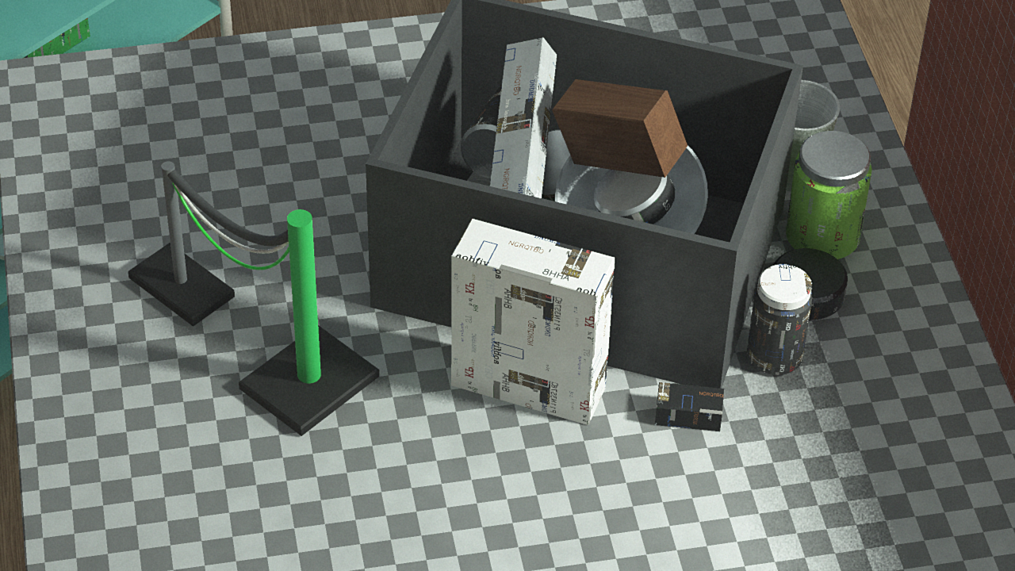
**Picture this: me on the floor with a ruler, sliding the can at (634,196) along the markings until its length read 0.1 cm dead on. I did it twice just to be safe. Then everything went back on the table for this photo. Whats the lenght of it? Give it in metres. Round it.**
I think there's been a mix-up: it looks like 0.1 m, not 0.1 cm.

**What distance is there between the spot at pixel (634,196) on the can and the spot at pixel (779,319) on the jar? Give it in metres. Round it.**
0.2 m

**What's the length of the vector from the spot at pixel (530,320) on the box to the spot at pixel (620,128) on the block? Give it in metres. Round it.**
0.2 m

